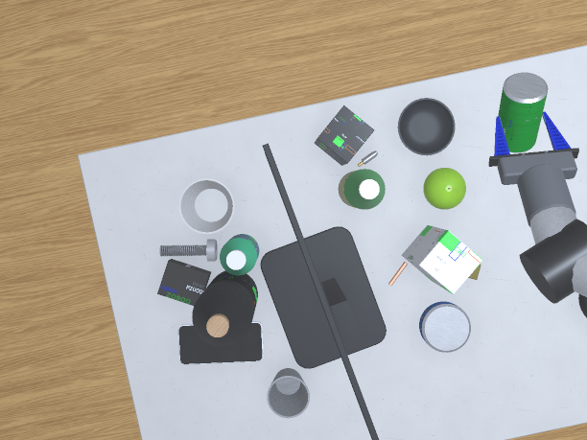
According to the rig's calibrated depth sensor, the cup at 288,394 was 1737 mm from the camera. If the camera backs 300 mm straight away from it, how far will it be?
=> 2037 mm
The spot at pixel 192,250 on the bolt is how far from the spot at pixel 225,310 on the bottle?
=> Roughly 350 mm
